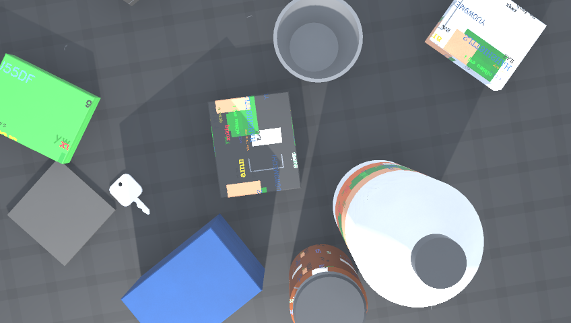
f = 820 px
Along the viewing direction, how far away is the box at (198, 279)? 68.8 cm.
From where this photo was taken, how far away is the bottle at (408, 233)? 50.5 cm.
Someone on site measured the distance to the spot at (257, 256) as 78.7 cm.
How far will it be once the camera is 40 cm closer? 38.7 cm.
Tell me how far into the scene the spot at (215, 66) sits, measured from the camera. 77.7 cm.
